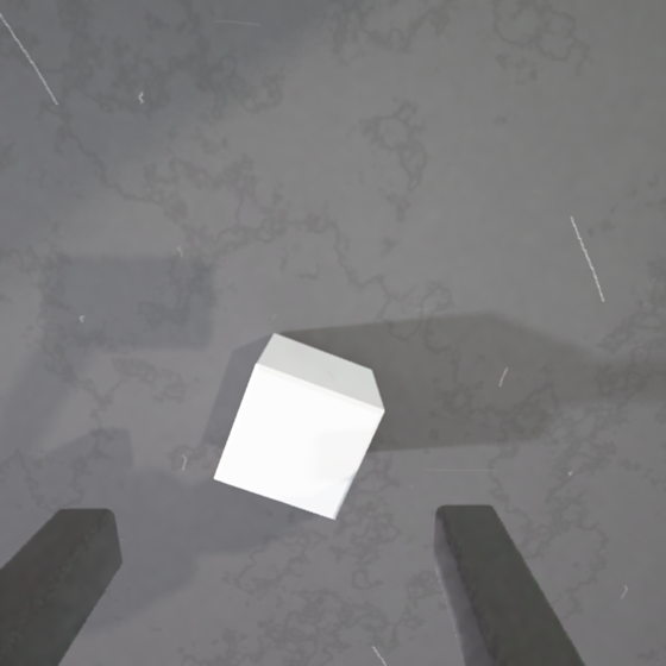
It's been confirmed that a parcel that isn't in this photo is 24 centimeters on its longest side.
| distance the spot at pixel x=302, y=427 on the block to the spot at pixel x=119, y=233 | 9 centimeters |
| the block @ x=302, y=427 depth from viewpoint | 11 centimeters |
